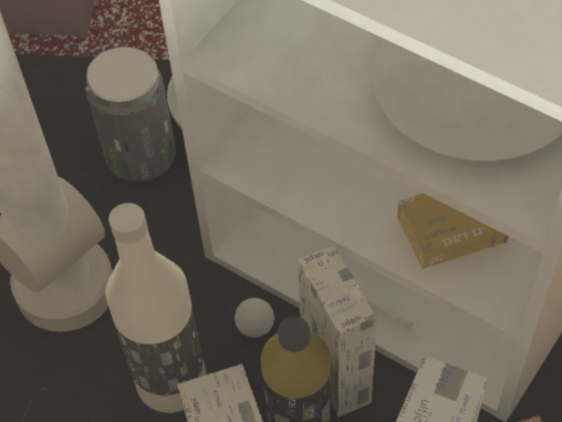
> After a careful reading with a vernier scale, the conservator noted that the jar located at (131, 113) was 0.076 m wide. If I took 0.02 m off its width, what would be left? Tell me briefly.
It works out to 0.056 m.
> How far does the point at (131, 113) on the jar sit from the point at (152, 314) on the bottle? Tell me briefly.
I get 0.287 m.
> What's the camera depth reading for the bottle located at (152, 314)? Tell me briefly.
That's 0.956 m.
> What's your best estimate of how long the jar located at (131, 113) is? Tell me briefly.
0.145 m.
